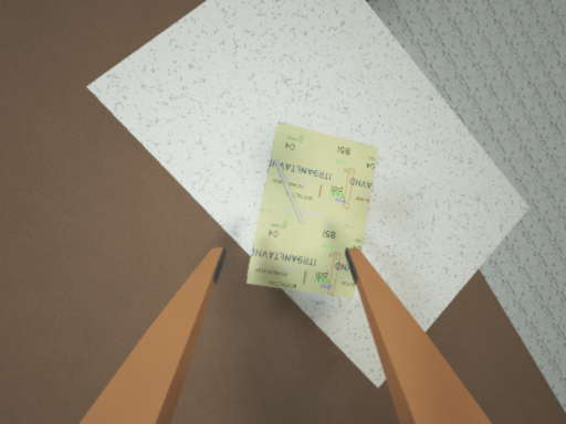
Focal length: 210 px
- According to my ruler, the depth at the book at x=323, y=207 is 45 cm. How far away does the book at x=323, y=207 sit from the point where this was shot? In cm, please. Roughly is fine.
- 45 cm
